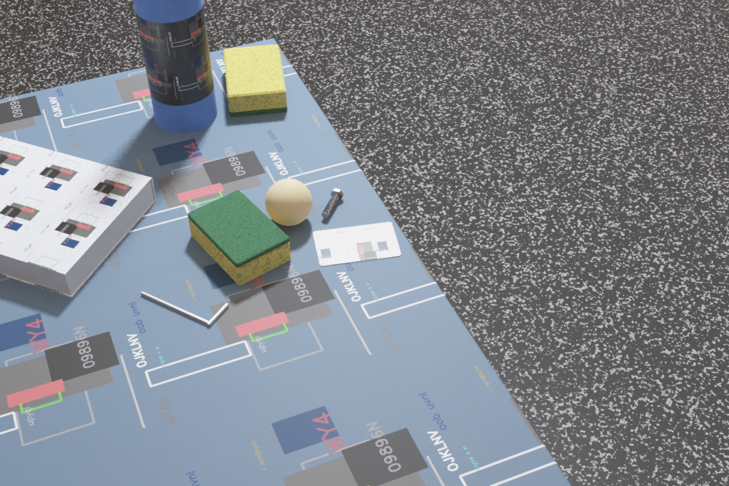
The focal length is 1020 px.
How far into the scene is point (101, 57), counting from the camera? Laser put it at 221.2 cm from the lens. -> 221.2 cm
